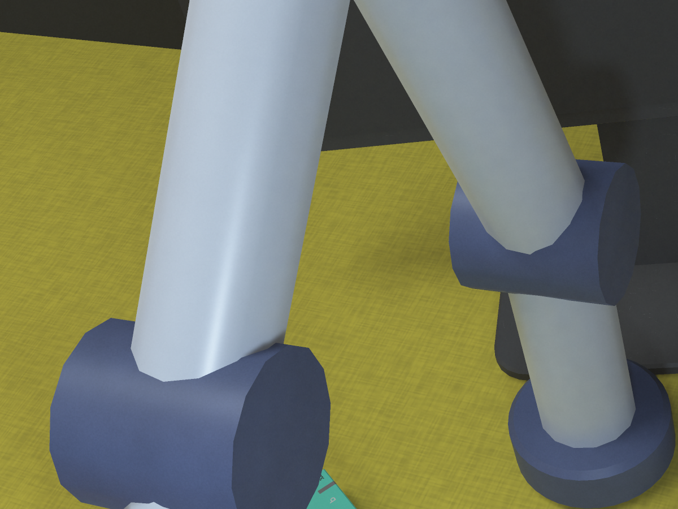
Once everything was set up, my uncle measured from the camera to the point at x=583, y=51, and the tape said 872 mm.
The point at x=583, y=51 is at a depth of 872 mm.
